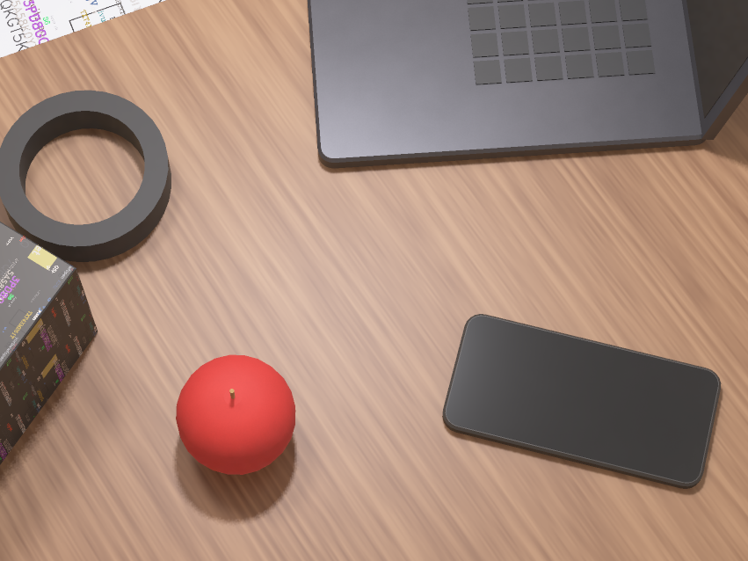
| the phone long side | 15.3 cm |
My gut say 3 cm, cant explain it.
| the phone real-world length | 15.3 cm |
